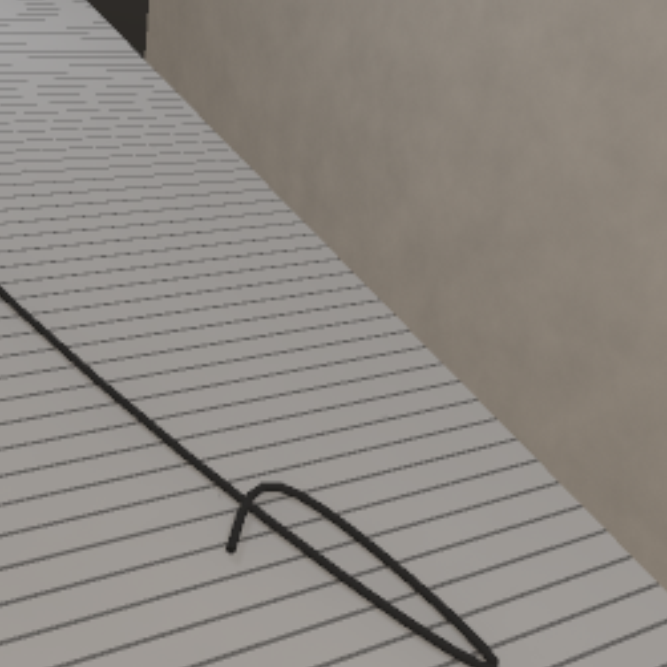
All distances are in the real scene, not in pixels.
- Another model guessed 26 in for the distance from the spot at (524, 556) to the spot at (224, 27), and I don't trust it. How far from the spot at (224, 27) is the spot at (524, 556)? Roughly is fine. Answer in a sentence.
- My estimate is 47 in.
